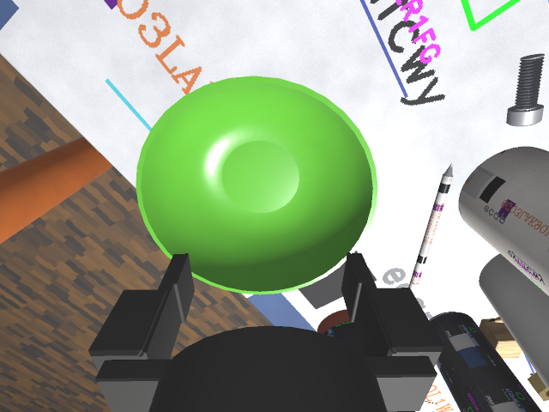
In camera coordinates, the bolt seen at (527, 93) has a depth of 19 cm.
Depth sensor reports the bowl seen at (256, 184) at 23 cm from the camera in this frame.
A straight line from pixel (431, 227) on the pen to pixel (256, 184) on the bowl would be 15 cm long.
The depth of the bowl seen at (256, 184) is 23 cm.
